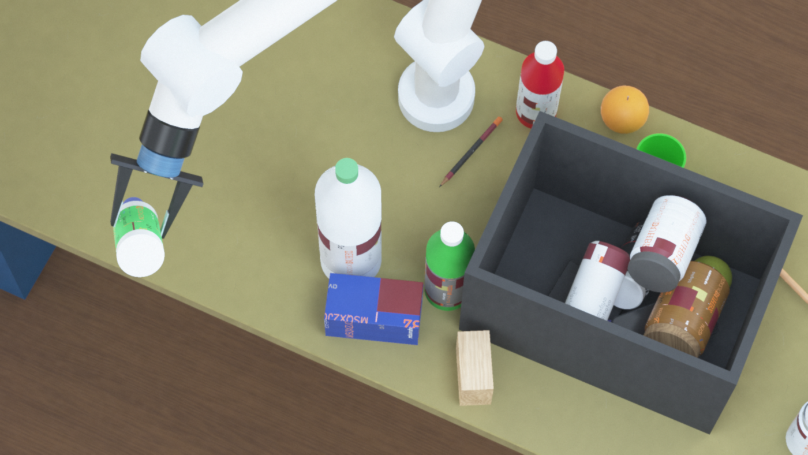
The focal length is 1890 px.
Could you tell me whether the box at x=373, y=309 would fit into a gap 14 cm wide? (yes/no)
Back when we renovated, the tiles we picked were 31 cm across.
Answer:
yes
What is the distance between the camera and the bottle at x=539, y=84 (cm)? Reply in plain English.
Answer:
Looks like 268 cm.
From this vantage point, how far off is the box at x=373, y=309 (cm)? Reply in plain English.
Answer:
262 cm.
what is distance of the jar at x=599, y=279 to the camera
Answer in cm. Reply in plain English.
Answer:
254 cm.
